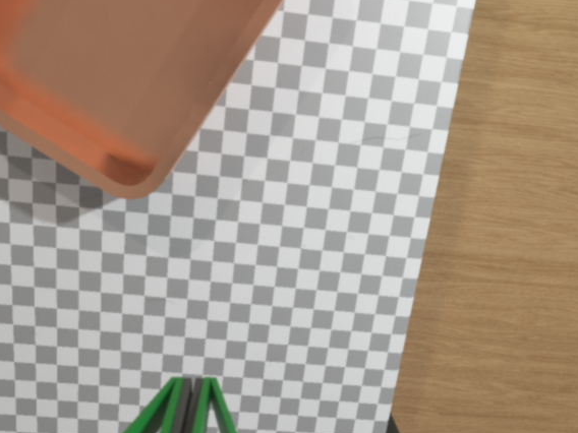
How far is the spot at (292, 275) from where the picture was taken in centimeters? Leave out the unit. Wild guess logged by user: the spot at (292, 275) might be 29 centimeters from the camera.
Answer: 25.6
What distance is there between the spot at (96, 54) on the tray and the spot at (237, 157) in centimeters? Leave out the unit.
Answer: 8.2
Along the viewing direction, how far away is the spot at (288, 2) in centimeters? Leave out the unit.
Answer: 21.7
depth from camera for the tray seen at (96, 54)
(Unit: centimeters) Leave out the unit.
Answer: 21.3
